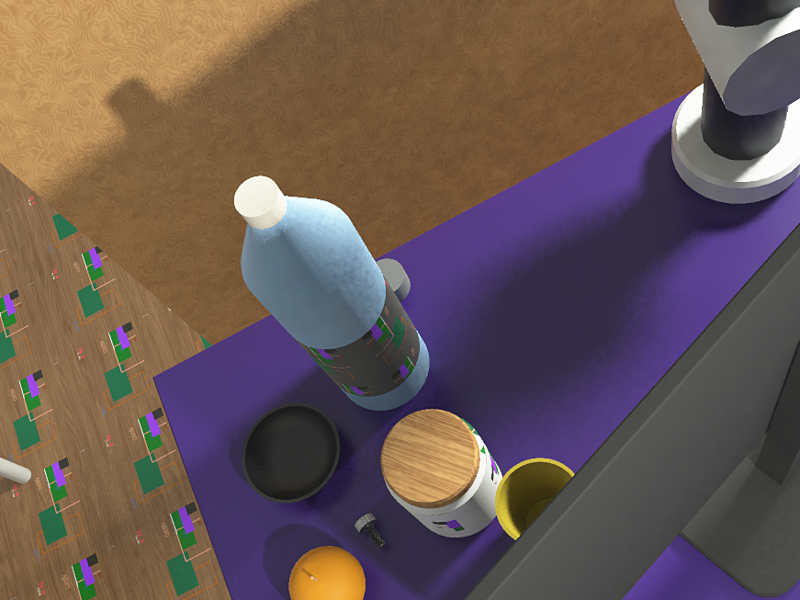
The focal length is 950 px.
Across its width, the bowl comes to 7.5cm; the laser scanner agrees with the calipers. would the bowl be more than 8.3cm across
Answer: No
